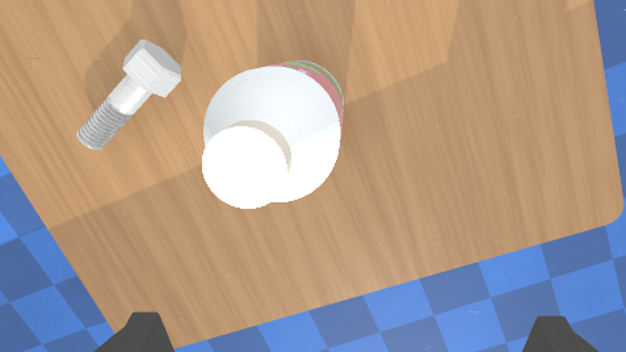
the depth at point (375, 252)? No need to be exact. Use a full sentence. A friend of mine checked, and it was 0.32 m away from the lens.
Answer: In camera coordinates, point (375, 252) has a depth of 0.32 m.
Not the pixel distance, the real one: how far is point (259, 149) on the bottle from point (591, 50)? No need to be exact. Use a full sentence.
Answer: A string stretched from point (259, 149) on the bottle to point (591, 50) would measure 0.25 m.
